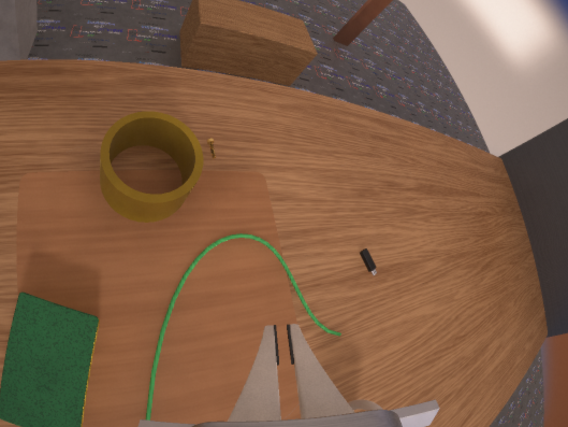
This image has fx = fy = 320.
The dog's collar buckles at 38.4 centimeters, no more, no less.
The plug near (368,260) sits 39.4 centimeters from the camera.
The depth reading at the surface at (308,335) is 31.9 centimeters.
